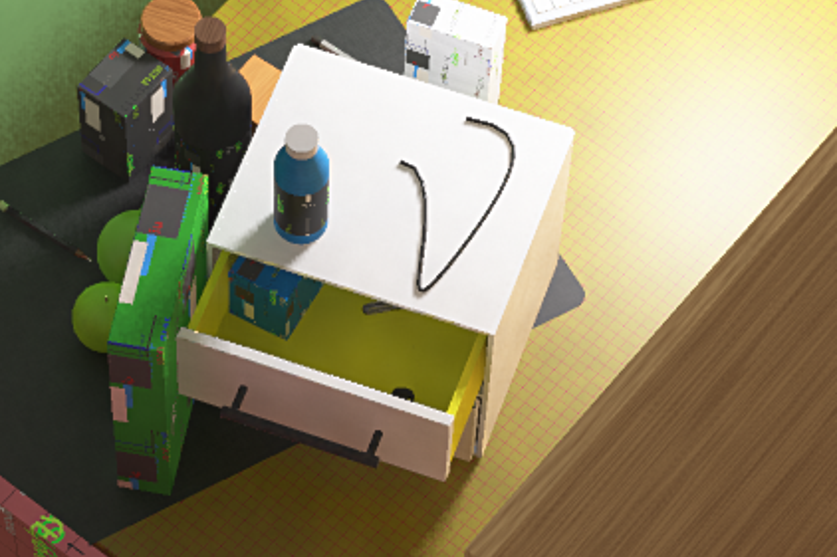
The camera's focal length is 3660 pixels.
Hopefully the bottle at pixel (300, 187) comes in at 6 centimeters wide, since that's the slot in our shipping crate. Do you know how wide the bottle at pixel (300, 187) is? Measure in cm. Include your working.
Depth ≈ 327.5 cm
Opposite edges: (274, 183), (328, 183)
Size in pixels = 328 − 274 = 54 px
Real size = depth × size in pixels / focal length = 327.5 × 54 / 3660 = 4.8 cm
